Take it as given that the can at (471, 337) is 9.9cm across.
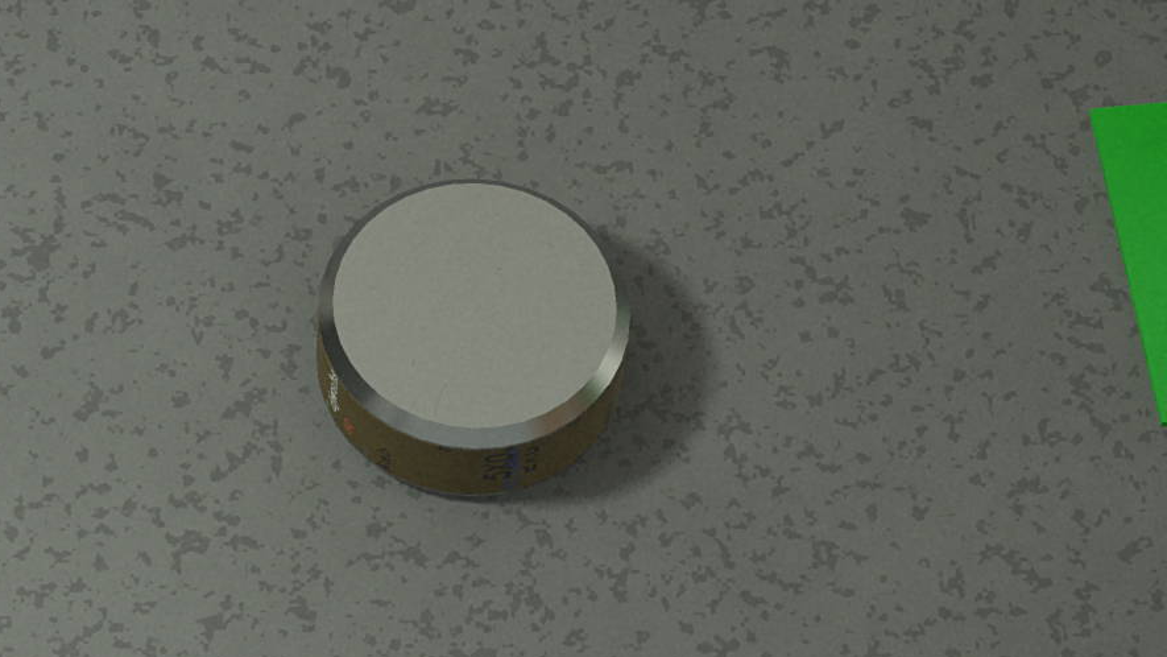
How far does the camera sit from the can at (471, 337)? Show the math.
Real span = 9.9 cm (as stated)
Edges: (317, 322), (625, 352)
Apparent span = √((625 − 317)² + (352 − 322)²) = 309 px
Focal length ≈ 4220 px
Depth = focal length × real span / apparent span = 4220 × 9.9 / 309 = 135.2 cm
